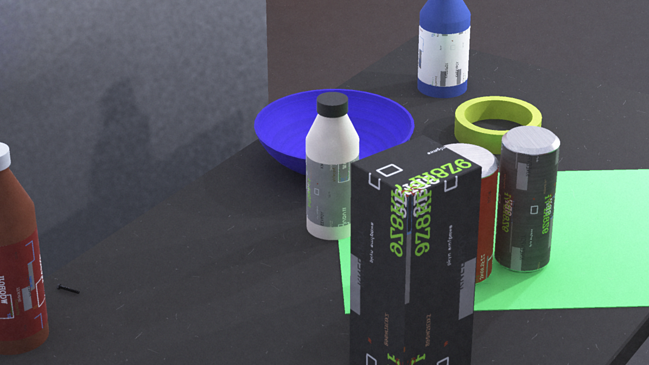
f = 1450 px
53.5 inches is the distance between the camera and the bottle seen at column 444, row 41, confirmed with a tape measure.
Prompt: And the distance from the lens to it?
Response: 53.5 inches

